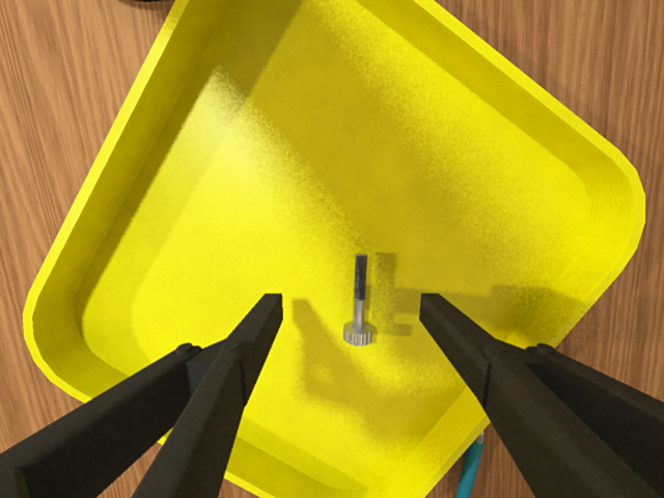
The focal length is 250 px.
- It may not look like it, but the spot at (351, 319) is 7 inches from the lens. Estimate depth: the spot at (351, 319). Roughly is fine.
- 7 inches
